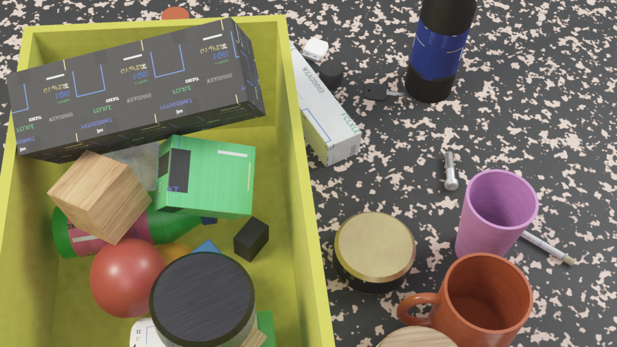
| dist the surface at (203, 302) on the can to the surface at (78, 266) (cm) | 23.1 |
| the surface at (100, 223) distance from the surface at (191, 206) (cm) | 7.8 |
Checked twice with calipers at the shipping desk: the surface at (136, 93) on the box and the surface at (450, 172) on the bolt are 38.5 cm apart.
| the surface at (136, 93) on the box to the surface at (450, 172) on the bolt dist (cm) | 38.5 |
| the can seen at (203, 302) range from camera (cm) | 57.3 |
